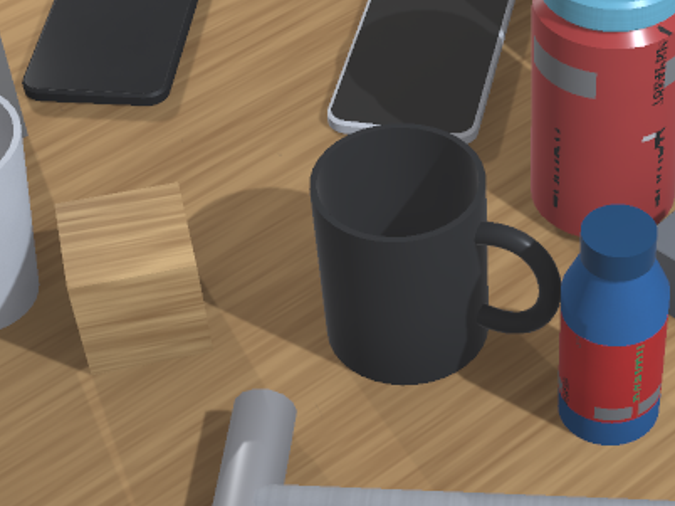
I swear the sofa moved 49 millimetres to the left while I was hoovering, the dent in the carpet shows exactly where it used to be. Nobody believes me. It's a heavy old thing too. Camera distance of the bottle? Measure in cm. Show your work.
Physical span ≈ 4.2 cm
Endpoints: (559, 322), (665, 327)
Span in the image = √((665 - 559)² + (327 - 322)²) = 106 px
Focal length ≈ 1720 px
Depth = focal length × physical span / span in the image = 1720 × 4.2 / 106 = 68.2 cm
